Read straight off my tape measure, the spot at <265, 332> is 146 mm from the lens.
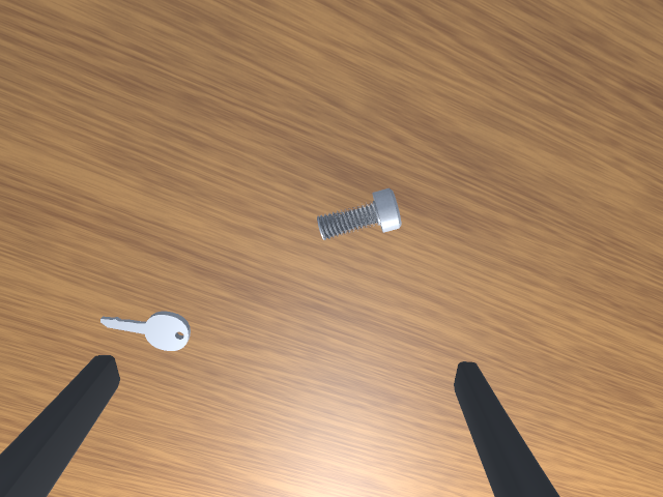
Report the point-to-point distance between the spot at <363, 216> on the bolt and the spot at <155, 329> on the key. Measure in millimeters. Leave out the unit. 89
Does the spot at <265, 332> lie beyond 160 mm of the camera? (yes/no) no
